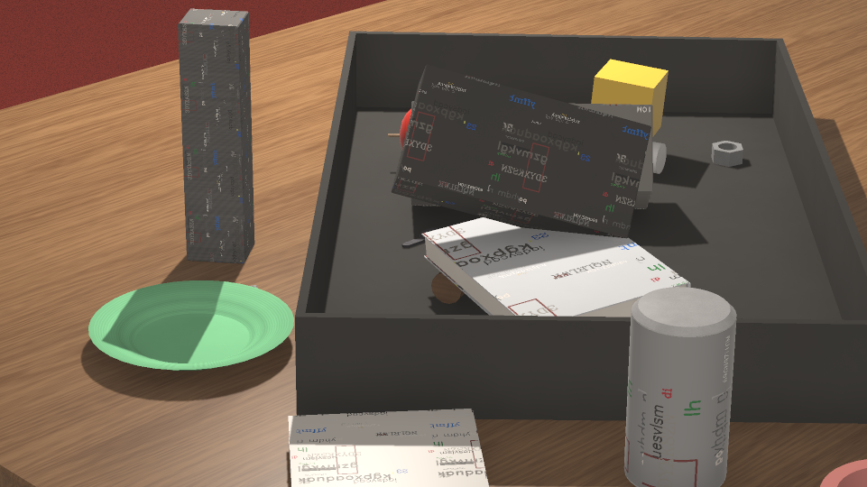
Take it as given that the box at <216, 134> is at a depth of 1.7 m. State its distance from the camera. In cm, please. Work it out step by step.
Distance from the camera = 170.0 cm, as given
So the depth is 170.0 cm.
